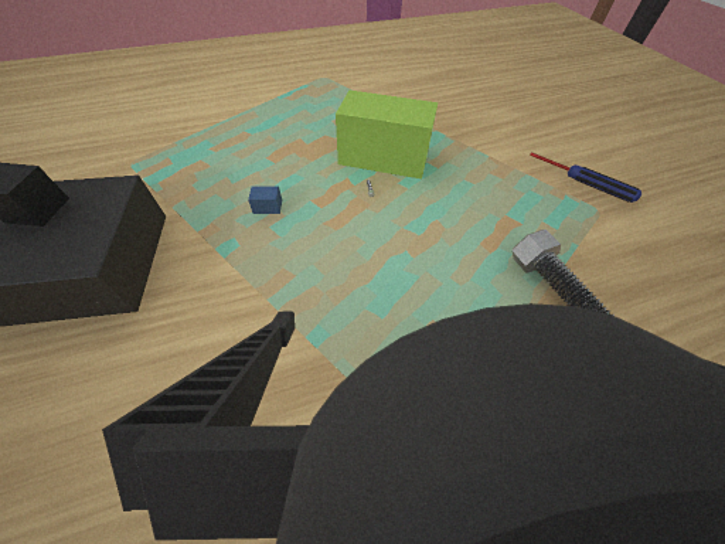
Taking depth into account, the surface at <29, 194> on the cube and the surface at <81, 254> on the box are 5.6cm apart.
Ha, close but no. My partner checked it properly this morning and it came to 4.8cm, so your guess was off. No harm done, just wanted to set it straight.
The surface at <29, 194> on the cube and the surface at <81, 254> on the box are 4.8cm apart.
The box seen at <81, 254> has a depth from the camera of 18.8cm.
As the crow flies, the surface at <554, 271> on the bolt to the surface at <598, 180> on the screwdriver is 13.4cm.
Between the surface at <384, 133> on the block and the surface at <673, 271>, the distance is 24.4cm.
